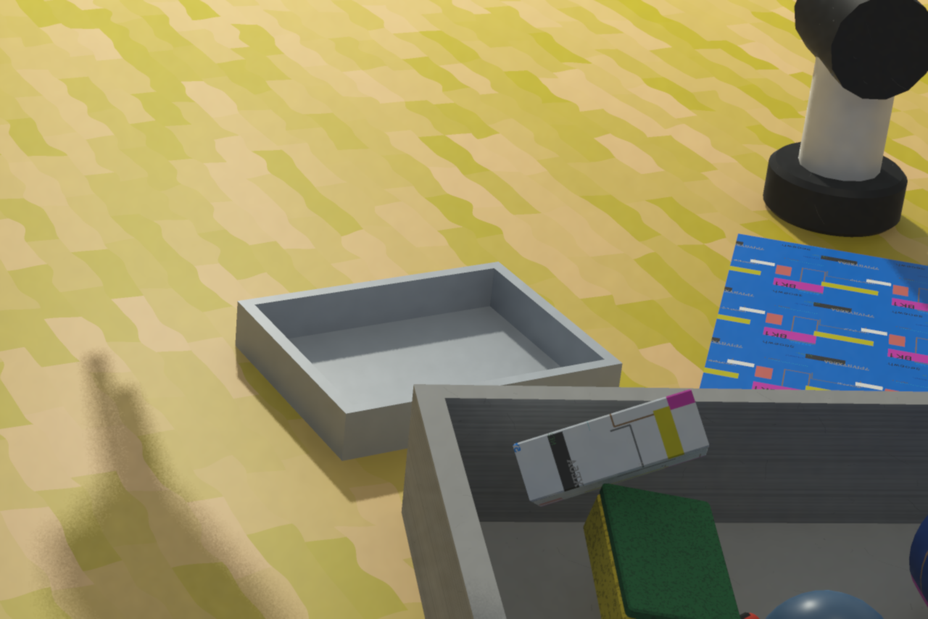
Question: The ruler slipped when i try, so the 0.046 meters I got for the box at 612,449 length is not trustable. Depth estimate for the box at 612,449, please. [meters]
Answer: 0.989 meters

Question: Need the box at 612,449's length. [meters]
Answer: 0.085 meters

